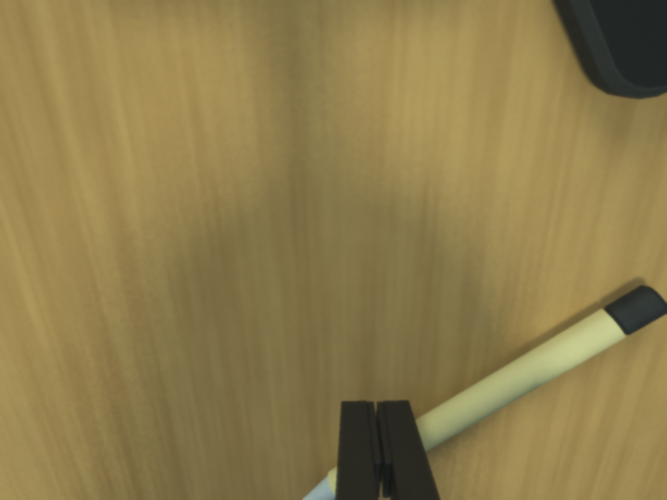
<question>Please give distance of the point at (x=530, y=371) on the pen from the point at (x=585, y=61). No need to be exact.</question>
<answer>roughly 7 centimeters</answer>
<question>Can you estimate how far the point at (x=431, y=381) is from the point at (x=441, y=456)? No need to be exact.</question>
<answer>The distance is about 3 centimeters.</answer>
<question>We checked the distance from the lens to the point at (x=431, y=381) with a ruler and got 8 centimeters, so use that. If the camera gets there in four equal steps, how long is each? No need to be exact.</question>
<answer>It works out to 2 centimeters.</answer>
